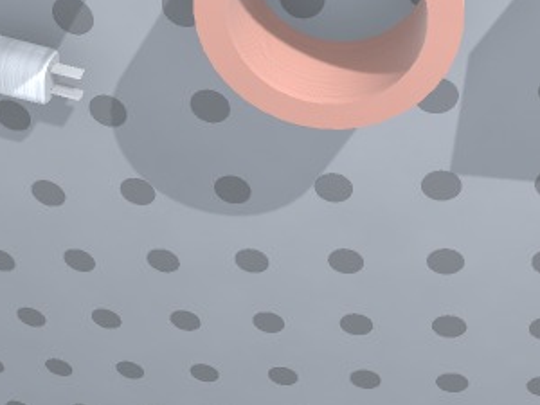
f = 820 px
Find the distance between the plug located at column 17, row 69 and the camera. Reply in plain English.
The distance from the camera to the plug located at column 17, row 69 is 14.9 in.
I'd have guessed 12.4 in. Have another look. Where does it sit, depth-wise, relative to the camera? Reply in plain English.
The distance from the camera to the plug located at column 17, row 69 is 14.9 in.
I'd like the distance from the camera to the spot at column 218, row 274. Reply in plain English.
The camera sees the spot at column 218, row 274 at a depth of 19.1 in.
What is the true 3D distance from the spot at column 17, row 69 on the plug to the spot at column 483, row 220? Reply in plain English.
The straight-line distance between the spot at column 17, row 69 on the plug and the spot at column 483, row 220 is 9.6 in.
